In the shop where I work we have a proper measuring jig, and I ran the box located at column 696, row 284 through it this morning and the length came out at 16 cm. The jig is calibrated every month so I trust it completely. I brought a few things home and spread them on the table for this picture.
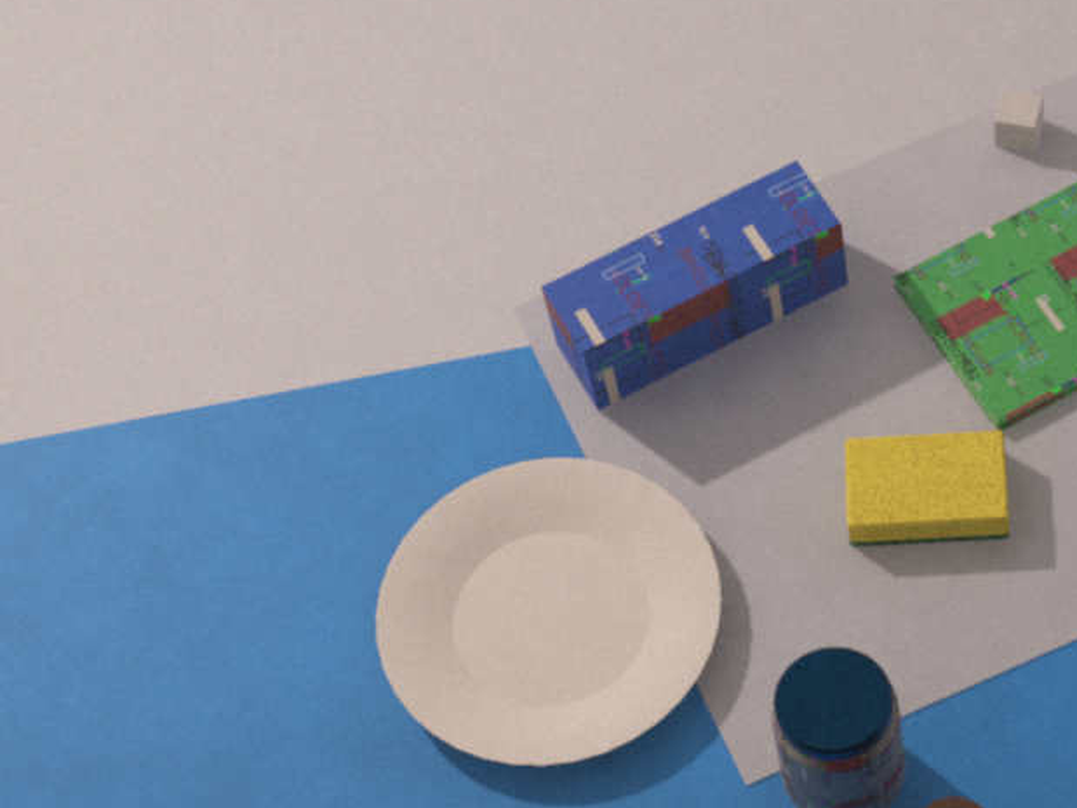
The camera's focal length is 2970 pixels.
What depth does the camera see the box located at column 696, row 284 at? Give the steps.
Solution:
Actual span ≈ 16.0 cm (from the question)
Endpoints: (562, 352), (834, 214)
Span in the image = √((834 − 562)² + (352 − 214)²) = 305 px
Distance = focal length × actual span ÷ span in the image = 2970 × 16.0 ÷ 305 = 155.8 cm
